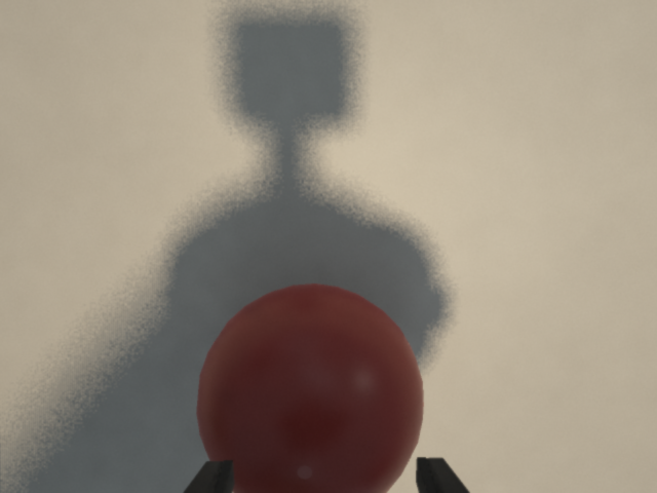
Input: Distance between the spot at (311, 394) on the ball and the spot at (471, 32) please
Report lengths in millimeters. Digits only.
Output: 134
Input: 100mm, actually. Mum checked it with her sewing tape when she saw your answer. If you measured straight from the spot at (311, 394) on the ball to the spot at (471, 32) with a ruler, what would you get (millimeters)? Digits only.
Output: 100
